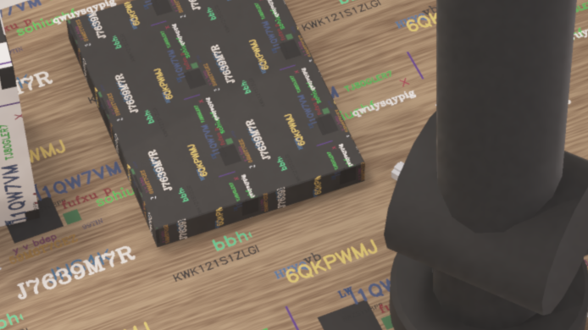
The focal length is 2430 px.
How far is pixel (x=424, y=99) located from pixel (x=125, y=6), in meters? 0.23 m
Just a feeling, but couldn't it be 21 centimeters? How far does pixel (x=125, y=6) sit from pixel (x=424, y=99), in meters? 0.23 m
